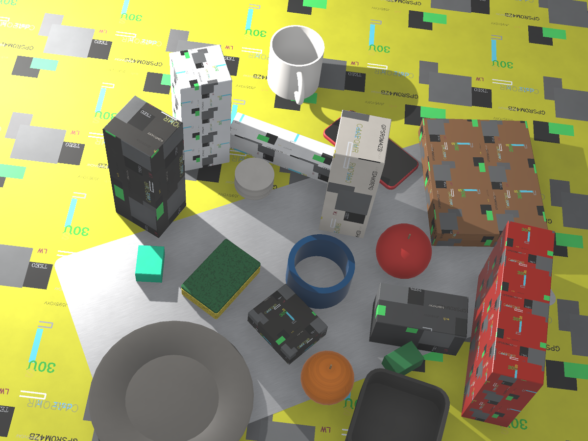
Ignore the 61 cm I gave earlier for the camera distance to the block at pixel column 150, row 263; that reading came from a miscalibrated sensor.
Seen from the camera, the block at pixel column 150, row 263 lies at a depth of 127.6 cm.
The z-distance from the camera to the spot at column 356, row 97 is 149.1 cm.
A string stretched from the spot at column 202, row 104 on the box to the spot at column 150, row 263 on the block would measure 23.3 cm.
